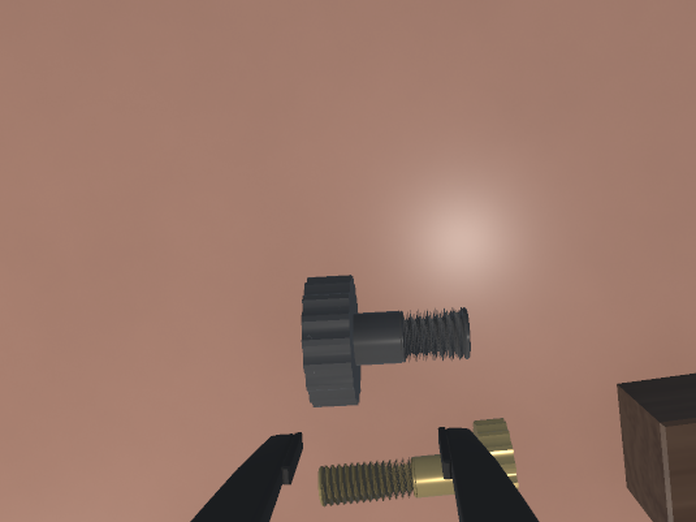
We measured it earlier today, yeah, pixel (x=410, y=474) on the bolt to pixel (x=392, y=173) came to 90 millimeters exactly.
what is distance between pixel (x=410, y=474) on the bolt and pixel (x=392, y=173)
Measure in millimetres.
Straight line: 90 millimeters.
